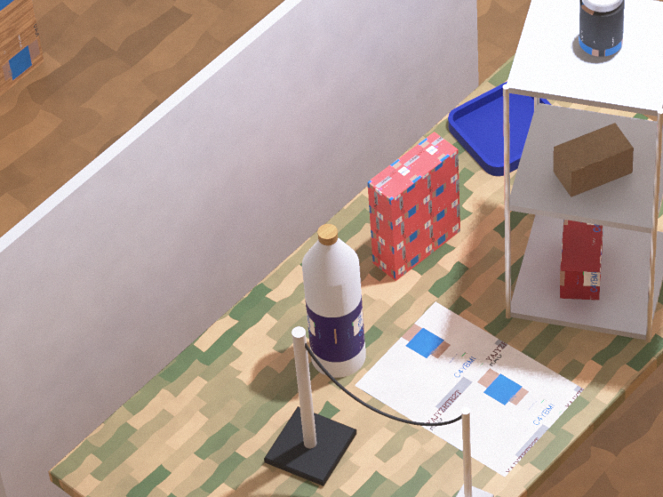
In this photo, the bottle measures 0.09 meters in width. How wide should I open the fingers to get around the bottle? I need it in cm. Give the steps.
True span = 9.0 cm, as given
So the width is 9.0 cm.
